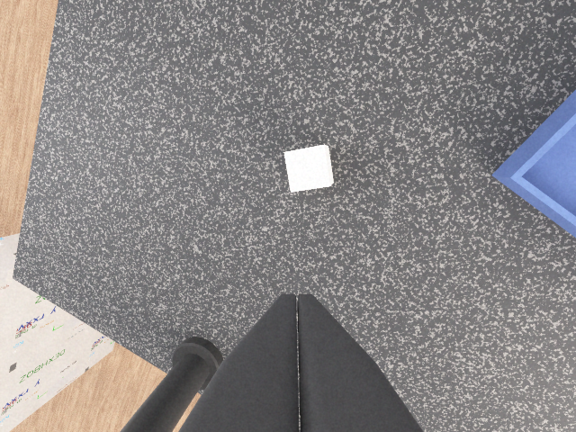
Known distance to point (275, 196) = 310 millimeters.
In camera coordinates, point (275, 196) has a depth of 310 millimeters.
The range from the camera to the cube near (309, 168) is 259 millimeters.
